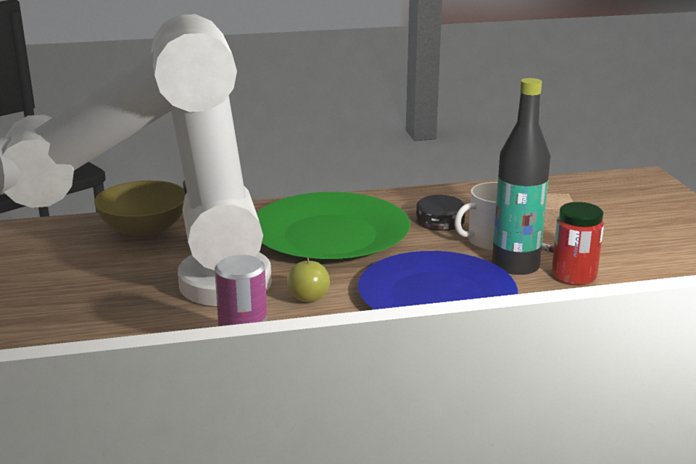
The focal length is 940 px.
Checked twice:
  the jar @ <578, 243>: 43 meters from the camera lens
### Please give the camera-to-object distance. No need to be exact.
I think there's been a mix-up: it looks like 1.4 meters, not 43 meters.

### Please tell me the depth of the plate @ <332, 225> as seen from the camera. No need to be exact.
Around 1.6 meters

